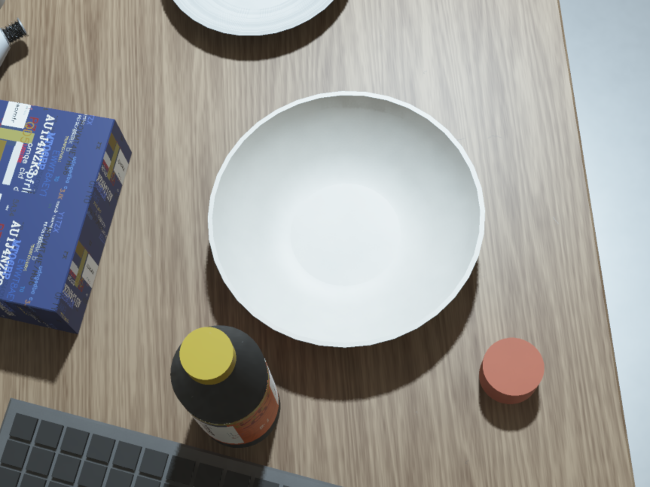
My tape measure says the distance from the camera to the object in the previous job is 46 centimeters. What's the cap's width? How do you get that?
Distance from the camera ≈ 68.7 cm
Endpoints: (483, 357), (538, 384)
Apparent size = √((538 − 483)² + (384 − 357)²) = 61 px
Focal length ≈ 1080 px
Real size = distance from the camera × apparent size / focal length = 68.7 × 61 / 1080 = 3.9 cm
